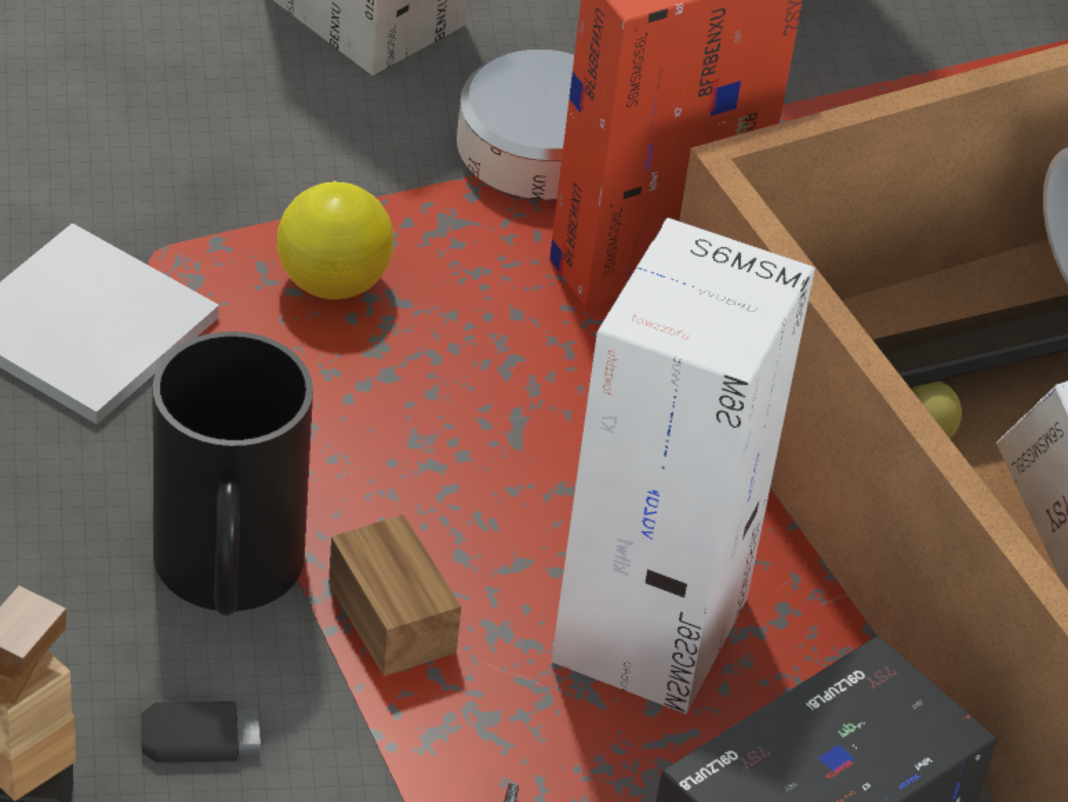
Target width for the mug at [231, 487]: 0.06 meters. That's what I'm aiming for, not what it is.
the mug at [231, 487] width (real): 0.07 meters
